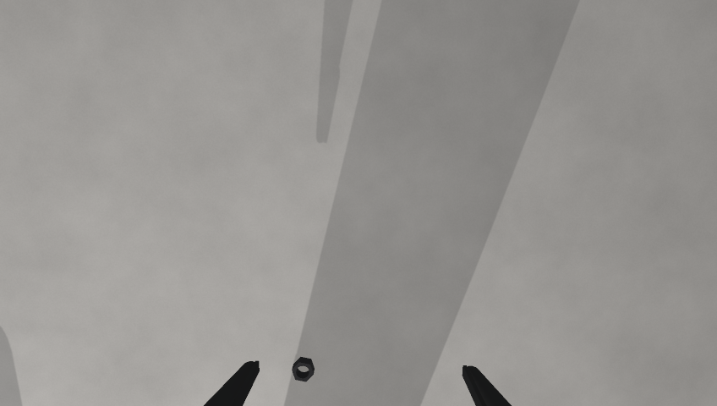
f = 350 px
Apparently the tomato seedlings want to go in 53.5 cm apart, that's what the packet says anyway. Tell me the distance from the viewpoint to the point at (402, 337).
~23.7 cm
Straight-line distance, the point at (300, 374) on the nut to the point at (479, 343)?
~12.3 cm
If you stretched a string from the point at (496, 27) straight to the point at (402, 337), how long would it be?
~20.5 cm
